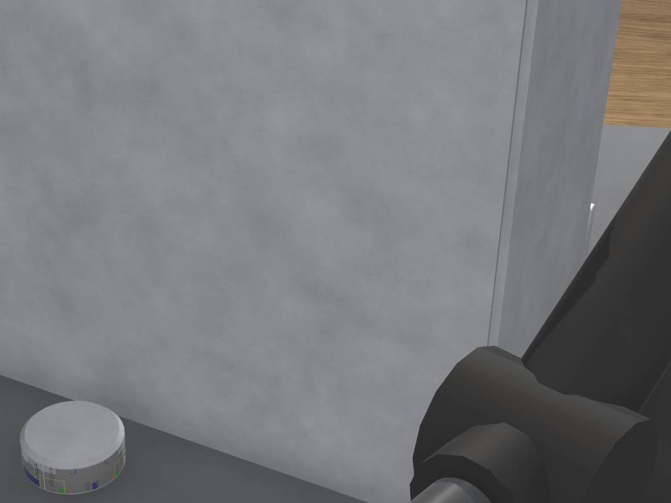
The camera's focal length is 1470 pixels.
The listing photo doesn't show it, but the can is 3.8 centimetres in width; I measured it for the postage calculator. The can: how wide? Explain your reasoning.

Physical span = 3.8 cm, as given
Answer: 3.8 cm
